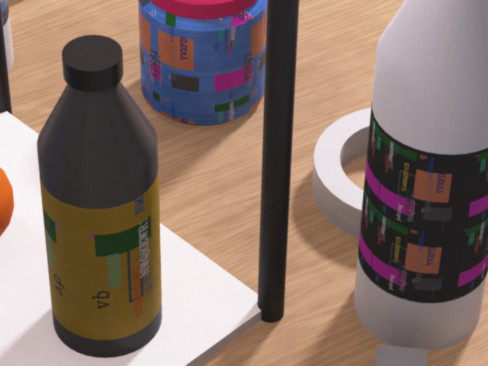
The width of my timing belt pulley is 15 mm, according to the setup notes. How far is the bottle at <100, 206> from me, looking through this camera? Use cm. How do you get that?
Physical size ~ 6.1 cm
Edge pixels: (42, 198), (159, 194)
Apparent size = sqrt((159 - 42)**2 + (198 - 194)**2) = 117 px
Focal length ~ 1570 px
Depth = focal length * physical size / apparent size = 1570 * 6.1 / 117 = 81.9 cm
